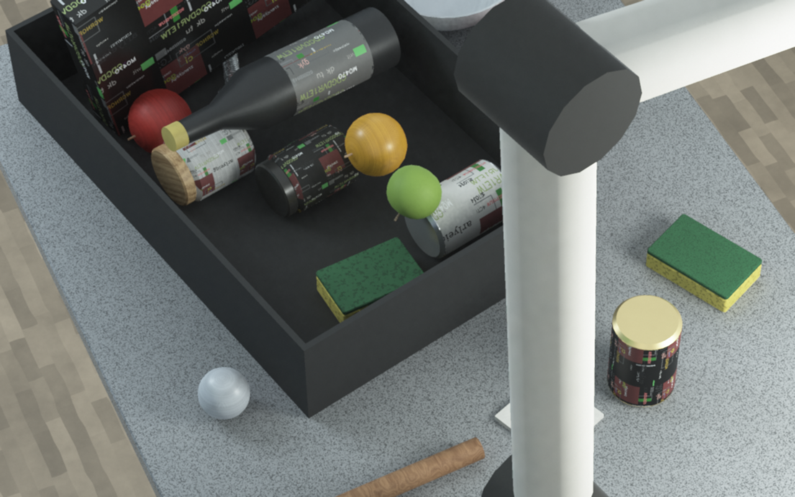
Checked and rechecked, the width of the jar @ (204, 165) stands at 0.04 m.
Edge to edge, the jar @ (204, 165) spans 0.04 m.
